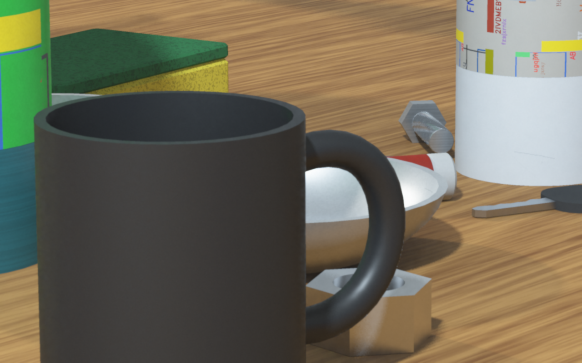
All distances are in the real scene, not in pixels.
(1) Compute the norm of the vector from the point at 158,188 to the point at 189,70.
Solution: approx. 42.2cm
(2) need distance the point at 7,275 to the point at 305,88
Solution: approx. 32.8cm
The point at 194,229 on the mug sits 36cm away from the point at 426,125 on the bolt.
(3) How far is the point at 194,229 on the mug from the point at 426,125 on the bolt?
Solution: 36cm
